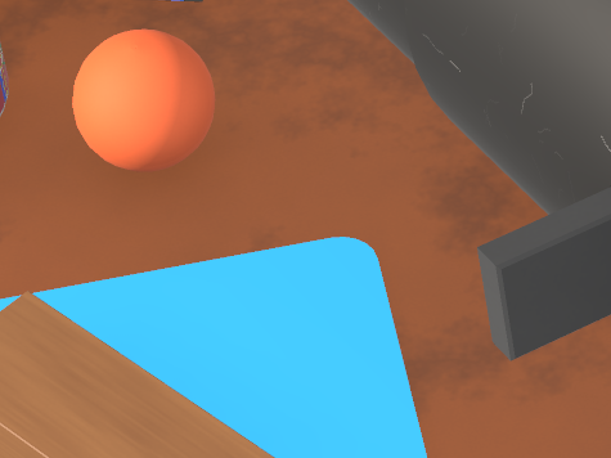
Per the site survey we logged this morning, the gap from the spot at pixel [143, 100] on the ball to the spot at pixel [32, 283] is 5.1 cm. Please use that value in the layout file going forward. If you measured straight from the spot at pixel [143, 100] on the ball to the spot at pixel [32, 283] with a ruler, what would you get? Straight line: 5.1 cm.
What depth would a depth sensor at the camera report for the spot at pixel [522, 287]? The camera is 38.2 cm from the spot at pixel [522, 287].
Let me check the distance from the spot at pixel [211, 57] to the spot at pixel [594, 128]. It comes to 46.1 cm.
